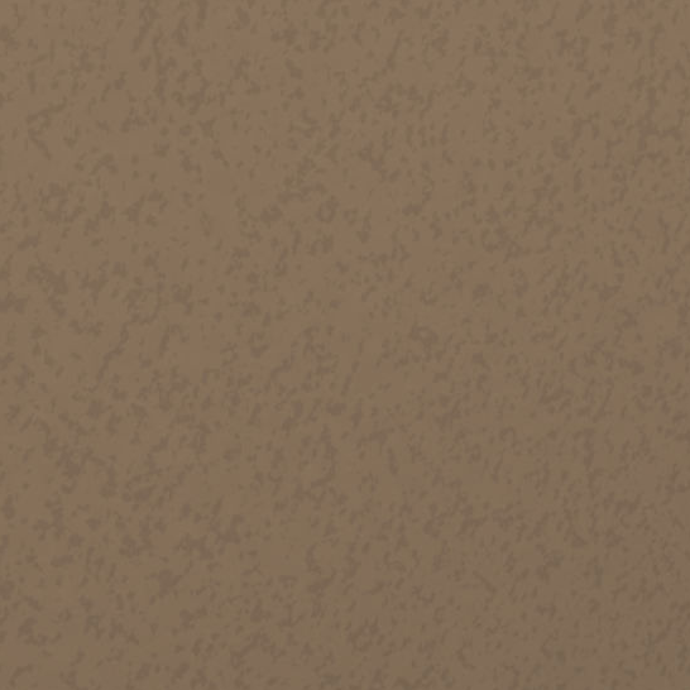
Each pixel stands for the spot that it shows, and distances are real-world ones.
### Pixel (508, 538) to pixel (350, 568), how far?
2.6 cm

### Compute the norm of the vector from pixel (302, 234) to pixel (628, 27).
5.3 cm

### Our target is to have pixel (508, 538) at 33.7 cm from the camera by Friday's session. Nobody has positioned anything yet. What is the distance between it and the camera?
34.1 cm

